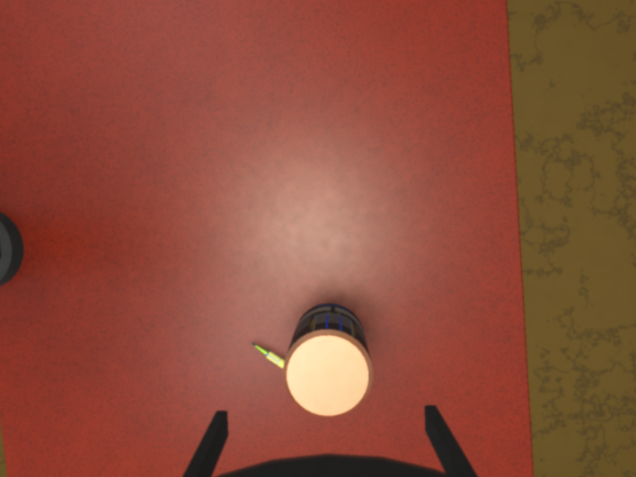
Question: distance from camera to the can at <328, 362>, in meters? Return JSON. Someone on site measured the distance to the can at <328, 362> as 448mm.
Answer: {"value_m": 0.448}

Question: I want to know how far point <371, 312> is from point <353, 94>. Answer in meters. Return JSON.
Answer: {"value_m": 0.303}

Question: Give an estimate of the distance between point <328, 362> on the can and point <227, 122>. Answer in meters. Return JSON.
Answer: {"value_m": 0.353}

